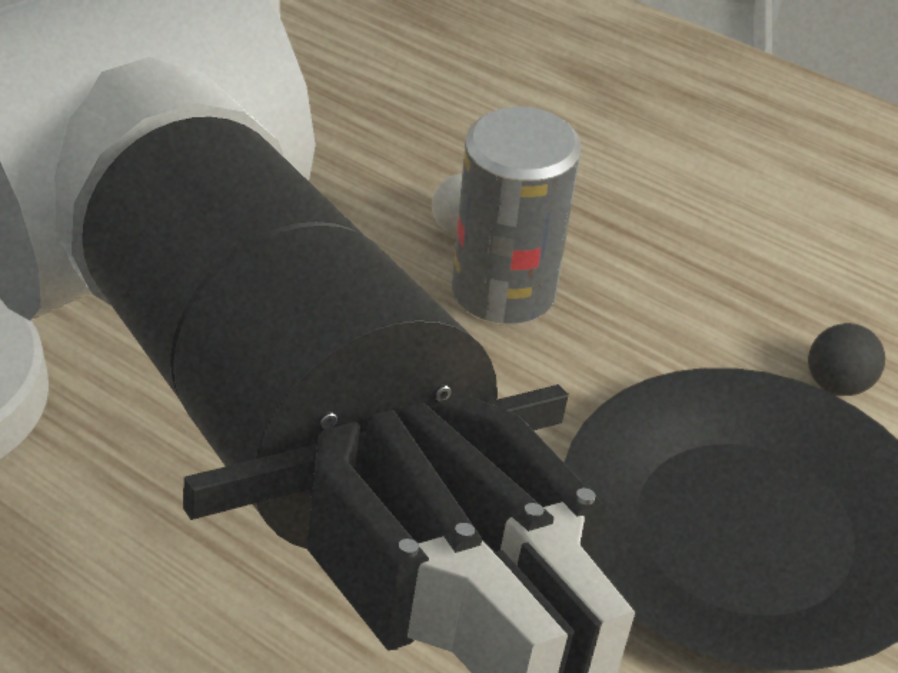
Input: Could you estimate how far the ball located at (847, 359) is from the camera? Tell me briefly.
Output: Approximately 820 millimeters.
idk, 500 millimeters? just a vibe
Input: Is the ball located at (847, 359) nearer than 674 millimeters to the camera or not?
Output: no
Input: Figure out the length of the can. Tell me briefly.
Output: Looks like 131 millimeters.
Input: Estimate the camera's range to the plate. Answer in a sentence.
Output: The plate sits about 786 millimeters away.
